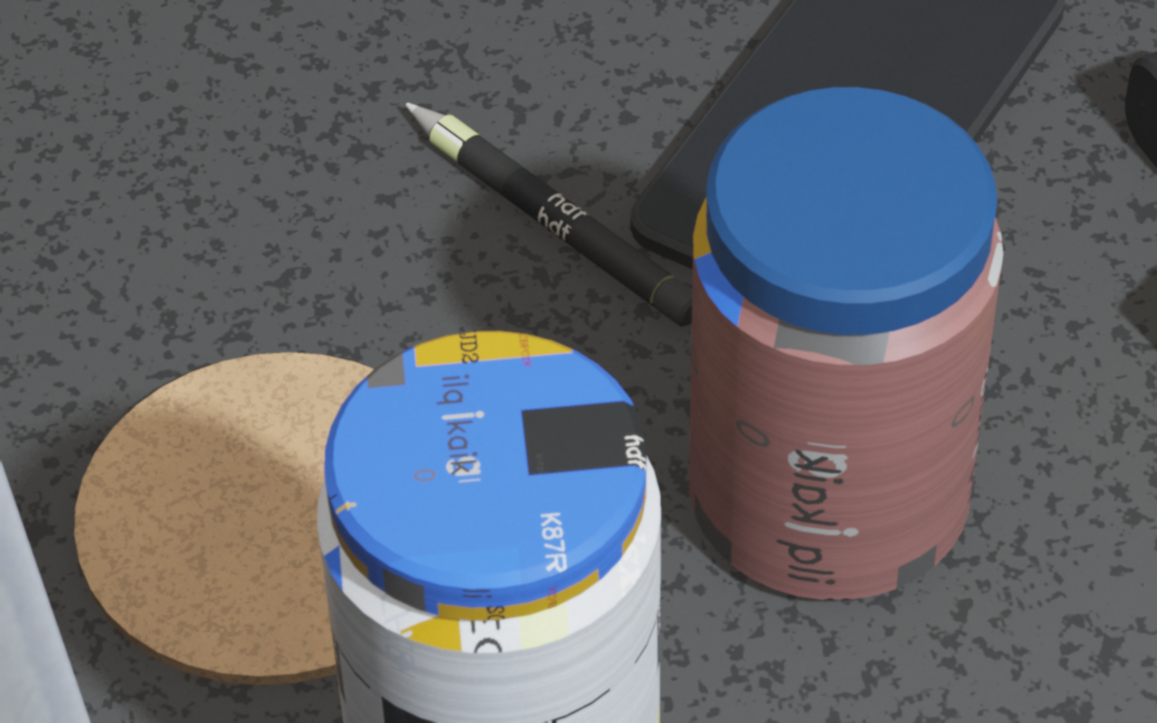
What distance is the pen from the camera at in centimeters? About 86.5 centimetres.
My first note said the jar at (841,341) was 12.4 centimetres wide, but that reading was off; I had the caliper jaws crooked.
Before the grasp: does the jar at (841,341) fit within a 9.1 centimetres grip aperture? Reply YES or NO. YES.
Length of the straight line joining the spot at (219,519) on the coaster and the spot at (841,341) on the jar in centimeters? About 18 centimetres.
